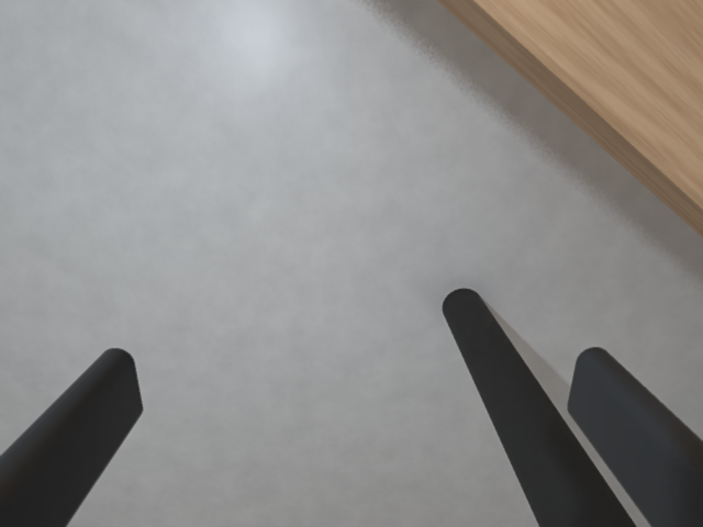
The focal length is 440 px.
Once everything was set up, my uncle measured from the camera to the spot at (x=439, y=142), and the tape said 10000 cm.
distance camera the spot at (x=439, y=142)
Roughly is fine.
10000 cm can't be right. It looks like about 85 cm.
